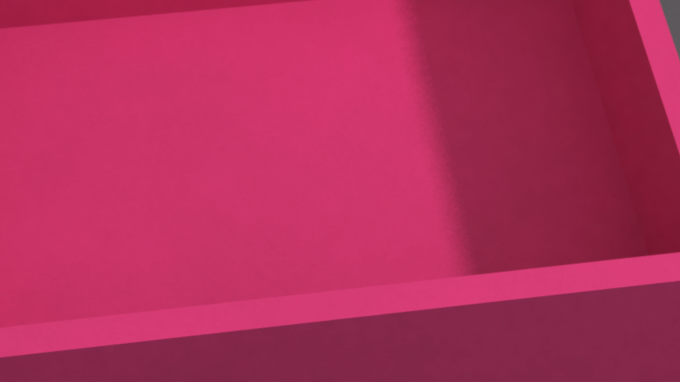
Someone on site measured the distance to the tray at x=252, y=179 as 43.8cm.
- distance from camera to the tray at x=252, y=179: 43.8cm
